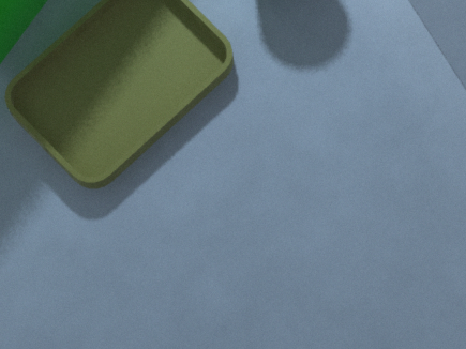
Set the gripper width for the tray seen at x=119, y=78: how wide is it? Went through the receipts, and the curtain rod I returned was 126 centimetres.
14 centimetres.
